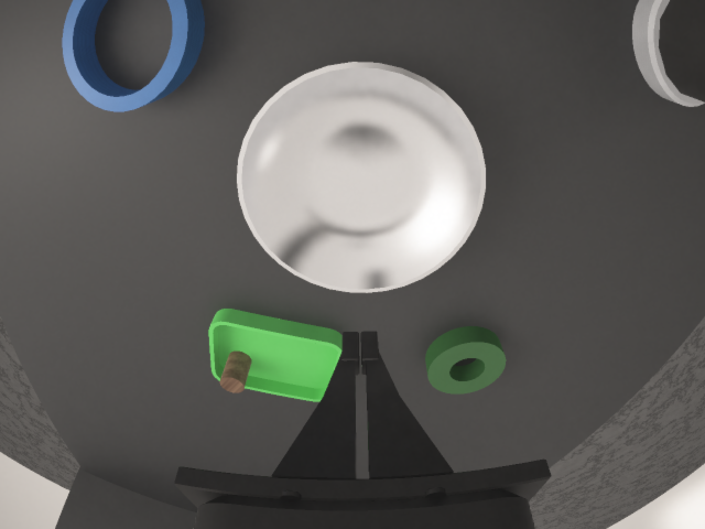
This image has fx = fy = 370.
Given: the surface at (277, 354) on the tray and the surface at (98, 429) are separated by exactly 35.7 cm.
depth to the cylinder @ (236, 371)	26.6 cm
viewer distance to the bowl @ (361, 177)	20.1 cm
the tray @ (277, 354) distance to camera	28.3 cm
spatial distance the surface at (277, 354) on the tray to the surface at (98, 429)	35.7 cm
